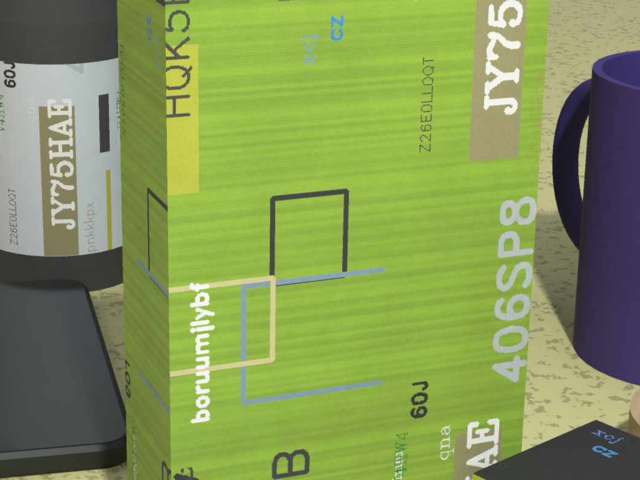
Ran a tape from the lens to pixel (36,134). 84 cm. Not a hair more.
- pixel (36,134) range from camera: 84 cm
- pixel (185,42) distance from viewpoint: 49.8 cm
